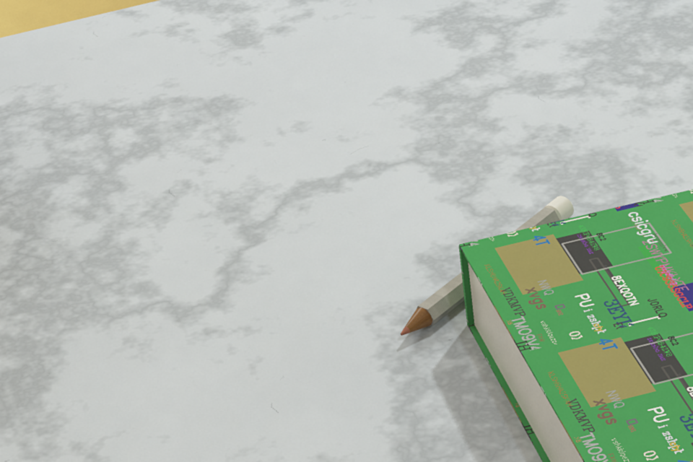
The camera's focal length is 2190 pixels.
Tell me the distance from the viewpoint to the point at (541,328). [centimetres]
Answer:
67.3
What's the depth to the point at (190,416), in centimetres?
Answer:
71.2
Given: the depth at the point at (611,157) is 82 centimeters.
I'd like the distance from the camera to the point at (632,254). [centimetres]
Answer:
70.2
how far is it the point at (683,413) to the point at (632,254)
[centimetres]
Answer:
8.7
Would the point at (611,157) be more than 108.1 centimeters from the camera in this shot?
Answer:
No
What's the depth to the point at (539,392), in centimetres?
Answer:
66.1
